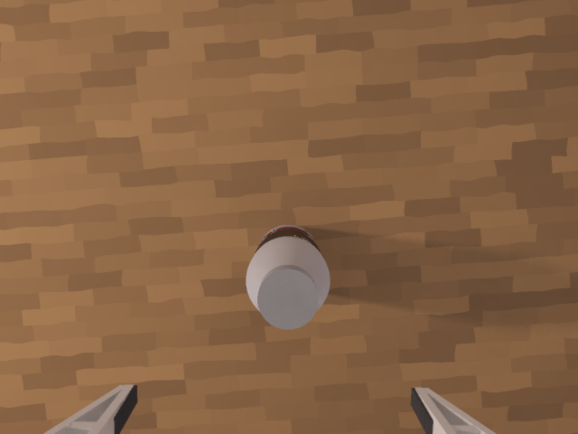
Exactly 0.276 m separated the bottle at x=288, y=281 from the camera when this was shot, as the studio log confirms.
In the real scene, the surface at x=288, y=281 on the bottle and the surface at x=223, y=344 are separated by 0.218 m, point to point.
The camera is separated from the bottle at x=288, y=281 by 0.276 m.
